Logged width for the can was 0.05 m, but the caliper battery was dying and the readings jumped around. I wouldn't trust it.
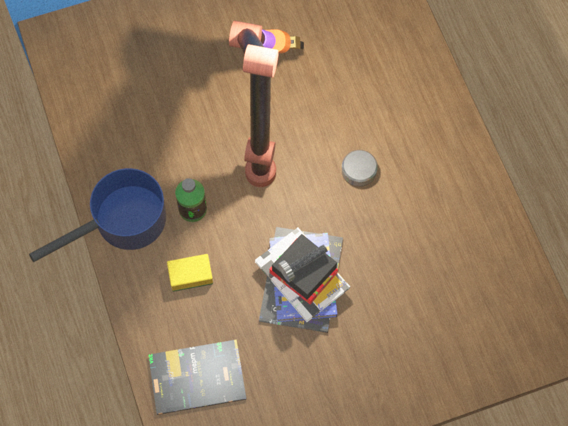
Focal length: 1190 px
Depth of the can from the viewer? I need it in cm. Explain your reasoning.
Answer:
Real size ≈ 8.5 cm
Endpoints: (341, 168), (377, 168)
Apparent size = 377 − 341 = 36 px
Distance from the camera = focal length × real size / apparent size = 1190 × 8.5 / 36 = 281.0 cm
